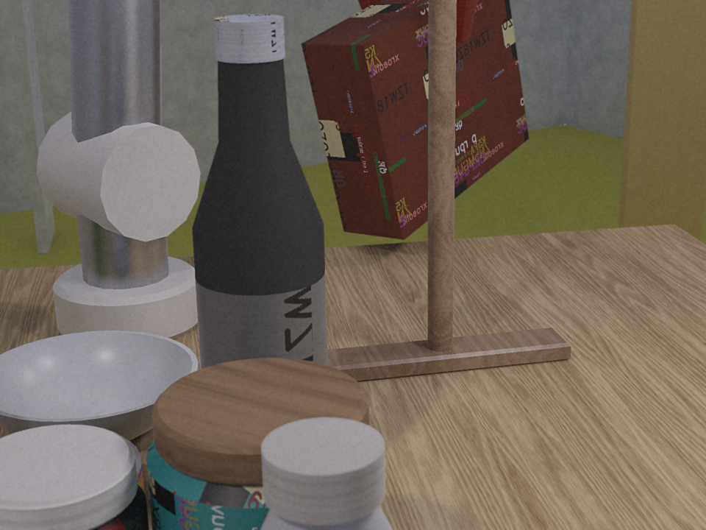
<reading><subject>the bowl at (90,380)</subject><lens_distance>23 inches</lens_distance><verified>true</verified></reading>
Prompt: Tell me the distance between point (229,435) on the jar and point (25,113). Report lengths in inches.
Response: about 108 inches

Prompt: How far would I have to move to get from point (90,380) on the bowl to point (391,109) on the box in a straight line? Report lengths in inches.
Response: about 10.8 inches

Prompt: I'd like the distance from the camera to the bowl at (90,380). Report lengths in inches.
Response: 23 inches

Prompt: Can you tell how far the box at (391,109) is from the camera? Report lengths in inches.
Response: about 29.2 inches

